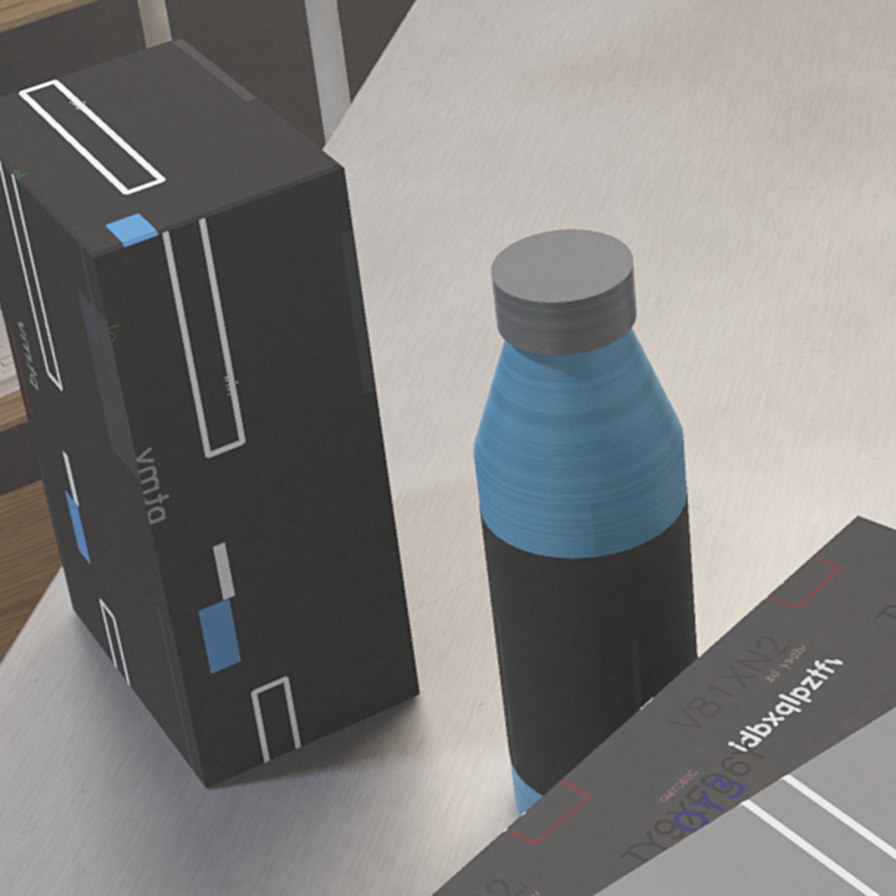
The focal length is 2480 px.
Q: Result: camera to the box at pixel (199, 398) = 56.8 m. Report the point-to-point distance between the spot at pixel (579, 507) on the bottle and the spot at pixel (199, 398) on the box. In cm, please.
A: 9.4 cm.
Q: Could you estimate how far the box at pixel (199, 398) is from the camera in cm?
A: It looks closer to 56.8 cm, so I'd double-check that 56.8 m.
